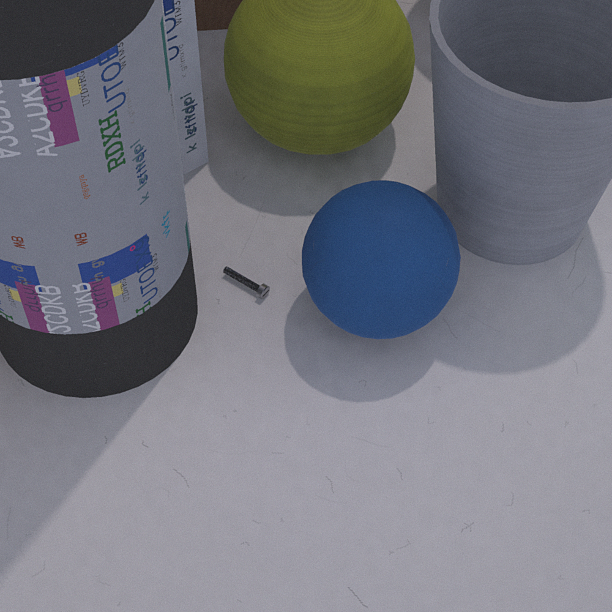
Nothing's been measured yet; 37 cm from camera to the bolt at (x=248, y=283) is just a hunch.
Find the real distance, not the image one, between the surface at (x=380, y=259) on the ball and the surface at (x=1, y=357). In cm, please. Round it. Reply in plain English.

Roughly 15 cm.

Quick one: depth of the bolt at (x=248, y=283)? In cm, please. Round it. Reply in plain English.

Looks like 42 cm.

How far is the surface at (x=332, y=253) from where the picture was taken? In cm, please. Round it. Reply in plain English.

The depth is 38 cm.

